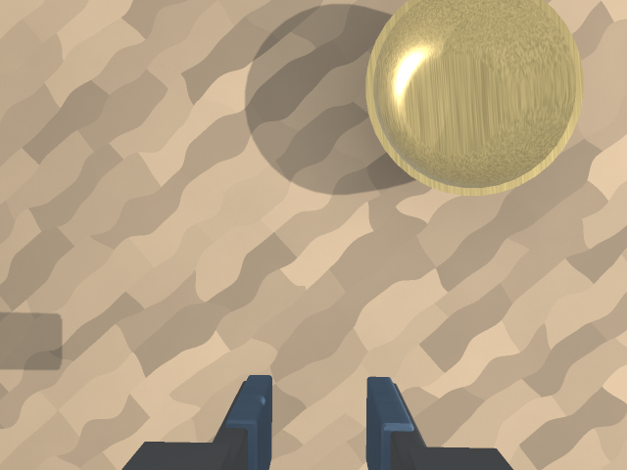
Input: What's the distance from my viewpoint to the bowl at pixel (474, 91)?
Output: 166 mm
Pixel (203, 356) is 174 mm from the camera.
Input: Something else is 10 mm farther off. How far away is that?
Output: 184 mm
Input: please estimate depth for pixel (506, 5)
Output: 149 mm
